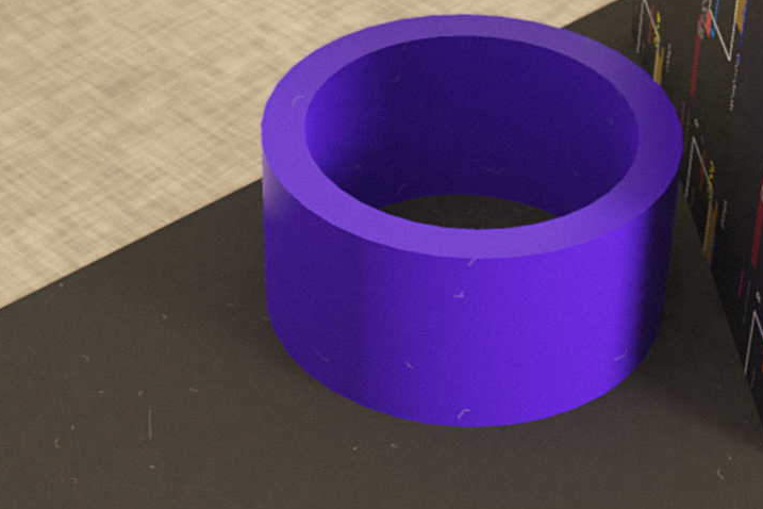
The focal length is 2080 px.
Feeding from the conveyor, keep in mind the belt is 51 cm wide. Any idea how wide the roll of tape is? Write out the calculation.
Depth ≈ 46.5 cm
Edge pixels: (264, 220), (673, 220)
Span in the image = 673 - 264 = 409 px
Real span = depth · span in the image / focal length = 46.5 · 409 / 2080 = 9.1 cm
